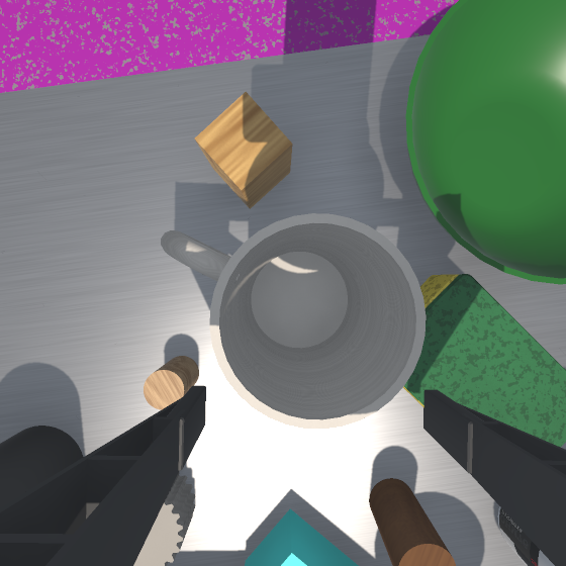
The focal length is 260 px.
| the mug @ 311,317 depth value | 6.4 inches |
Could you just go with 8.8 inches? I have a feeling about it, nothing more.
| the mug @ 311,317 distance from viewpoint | 6.4 inches |
